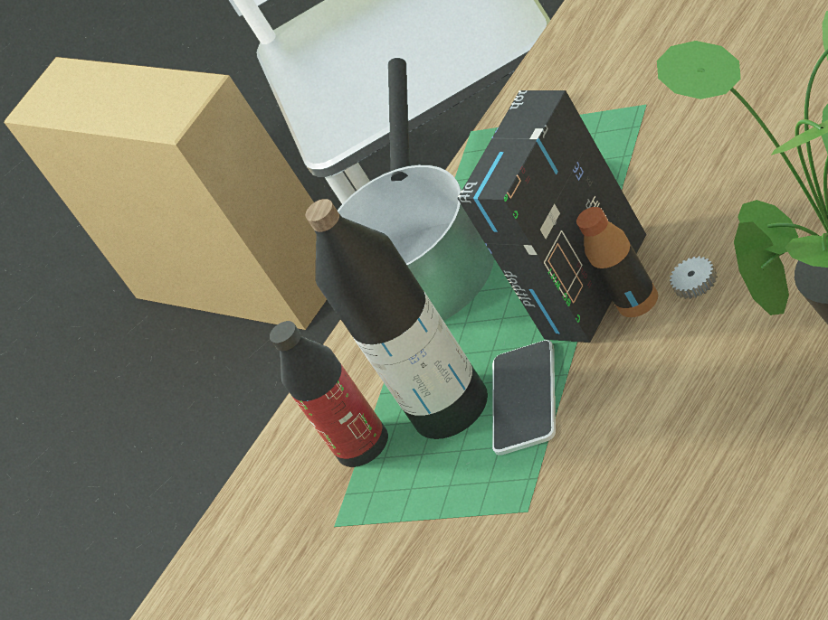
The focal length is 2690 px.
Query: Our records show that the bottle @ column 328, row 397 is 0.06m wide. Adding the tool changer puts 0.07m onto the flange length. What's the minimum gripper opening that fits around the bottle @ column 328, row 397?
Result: 0.06m
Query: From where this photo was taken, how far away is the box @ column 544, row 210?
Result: roughly 2.74m
